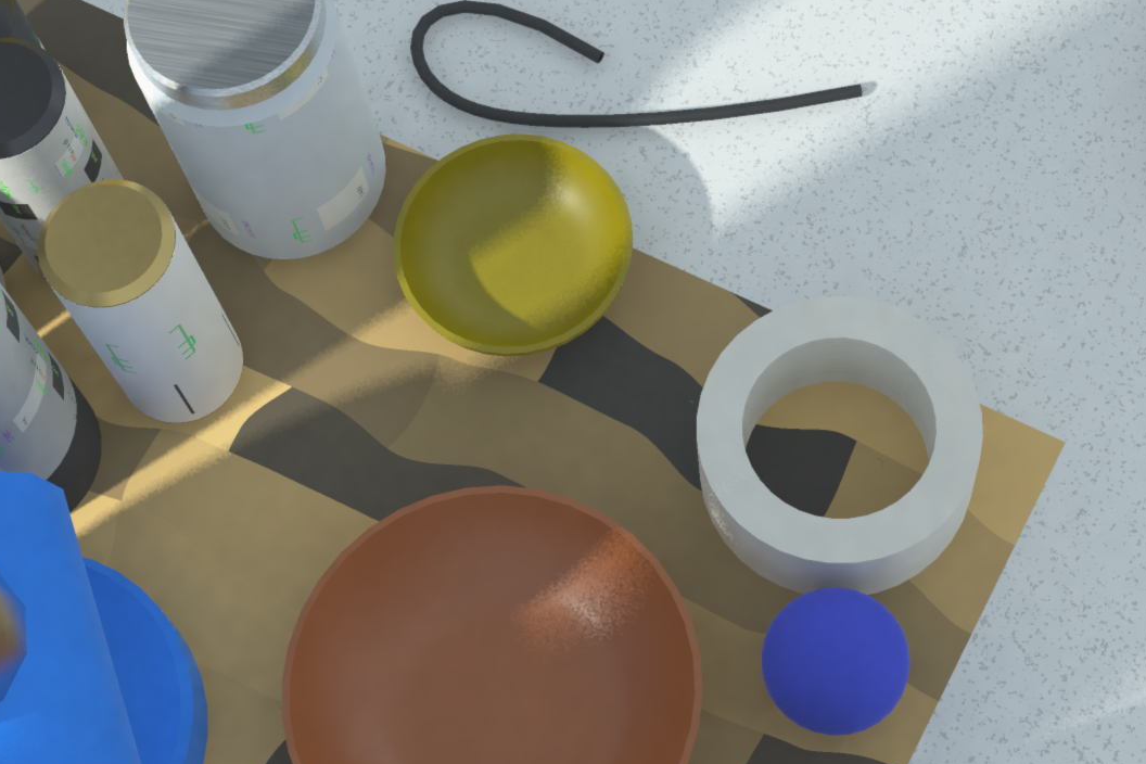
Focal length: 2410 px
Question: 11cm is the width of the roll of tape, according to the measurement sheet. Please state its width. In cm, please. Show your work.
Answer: Real span ≈ 11.0 cm (your figure)
So the width is 11.0 cm.
